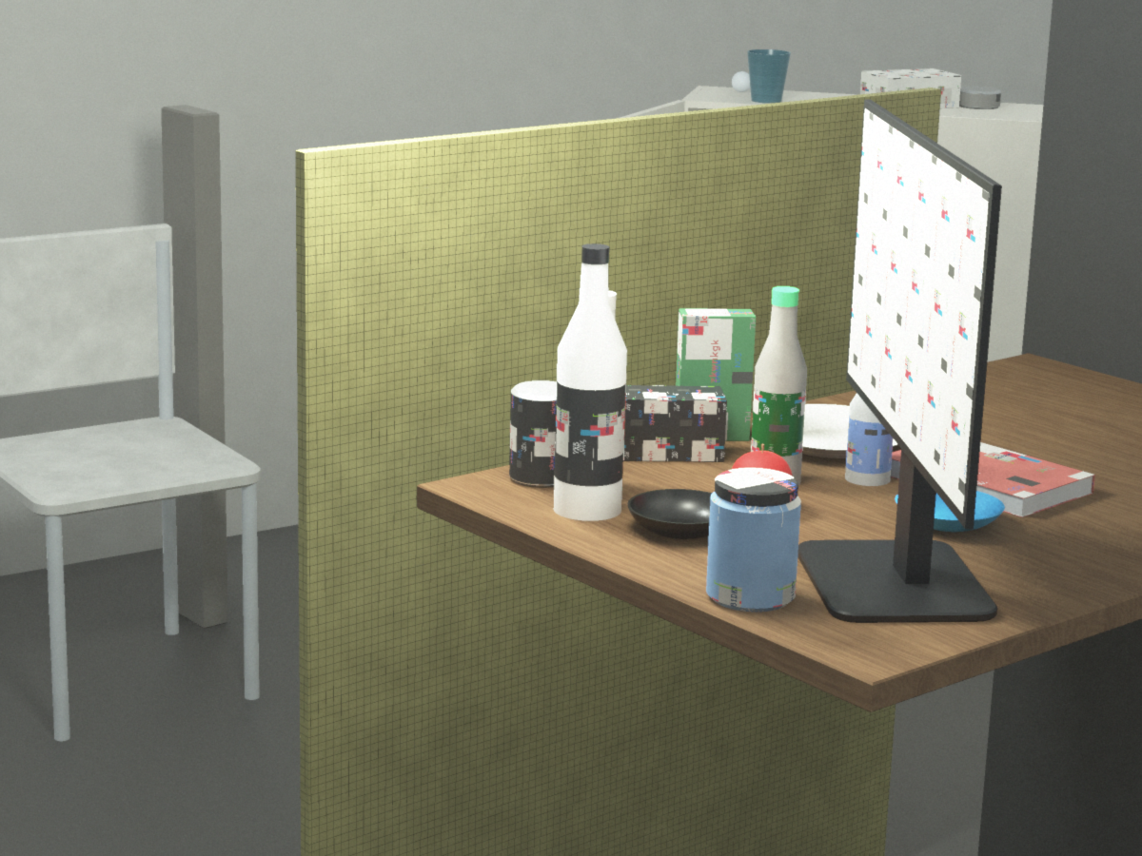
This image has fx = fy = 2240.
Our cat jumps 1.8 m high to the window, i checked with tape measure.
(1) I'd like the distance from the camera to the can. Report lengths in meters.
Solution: Approximately 2.56 m.
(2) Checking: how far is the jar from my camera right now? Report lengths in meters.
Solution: Approximately 2.19 m.
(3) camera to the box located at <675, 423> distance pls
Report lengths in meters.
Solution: Approximately 2.68 m.
